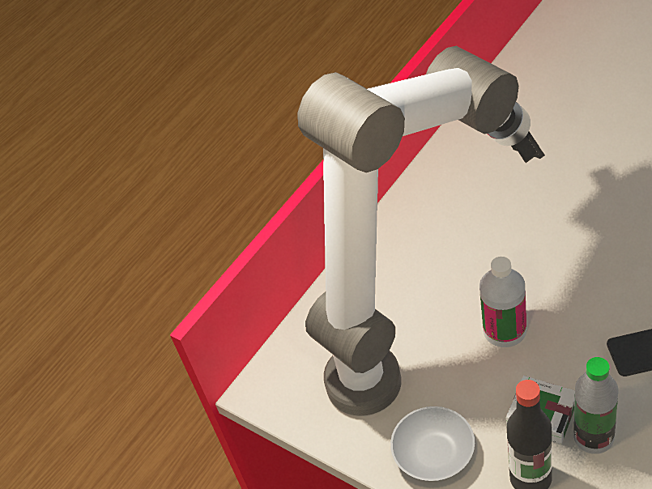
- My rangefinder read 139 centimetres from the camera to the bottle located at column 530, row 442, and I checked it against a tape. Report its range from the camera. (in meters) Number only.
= 1.39
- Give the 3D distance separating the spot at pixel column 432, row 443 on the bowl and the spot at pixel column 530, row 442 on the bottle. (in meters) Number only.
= 0.22
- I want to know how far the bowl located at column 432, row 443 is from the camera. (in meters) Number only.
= 1.57
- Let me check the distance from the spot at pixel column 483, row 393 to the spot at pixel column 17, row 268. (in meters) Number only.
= 1.92
